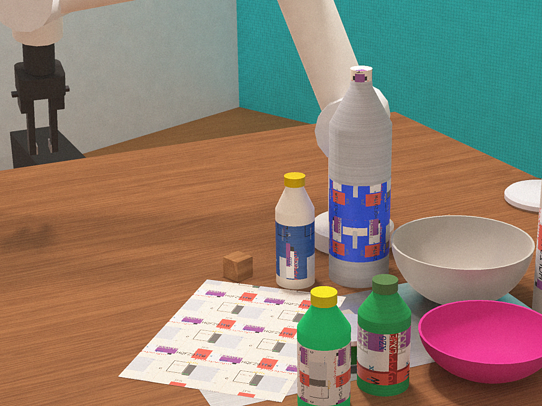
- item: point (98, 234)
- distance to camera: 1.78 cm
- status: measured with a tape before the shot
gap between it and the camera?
About 1.78m, going by the photo. Is 1.78 cm a typo?
